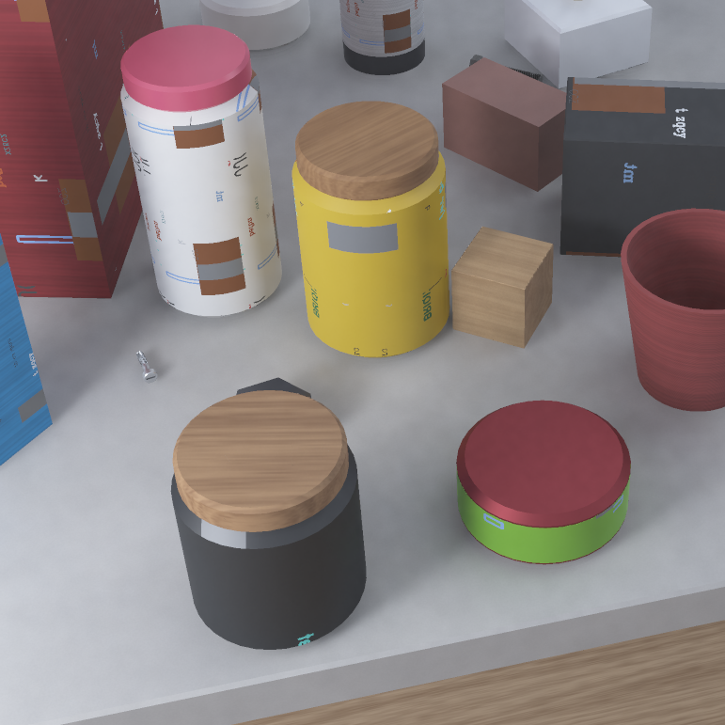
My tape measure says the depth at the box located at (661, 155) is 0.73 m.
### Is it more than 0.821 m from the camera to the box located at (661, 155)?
nope

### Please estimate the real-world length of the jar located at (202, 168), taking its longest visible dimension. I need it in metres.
0.138 m

